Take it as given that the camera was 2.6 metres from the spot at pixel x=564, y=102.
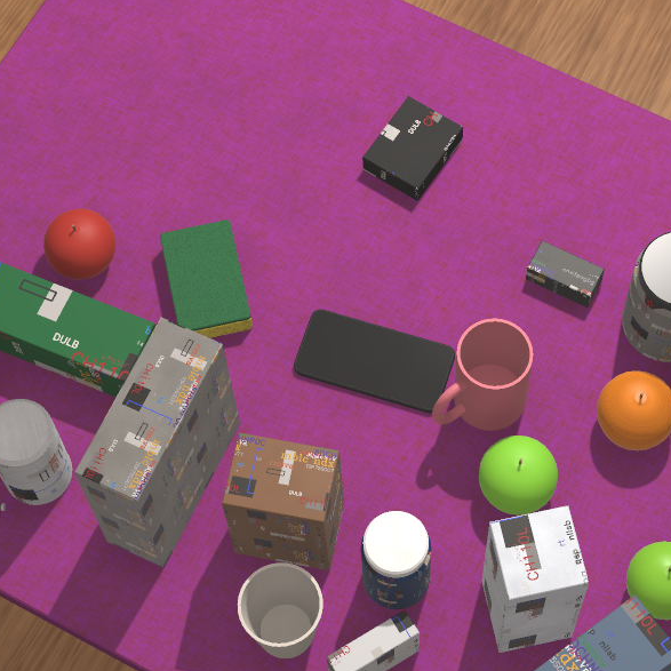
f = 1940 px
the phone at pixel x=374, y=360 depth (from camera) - 2.45 metres
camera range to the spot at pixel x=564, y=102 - 2.6 metres
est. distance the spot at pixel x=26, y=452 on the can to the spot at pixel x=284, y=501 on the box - 0.31 metres
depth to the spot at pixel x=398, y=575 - 2.21 metres
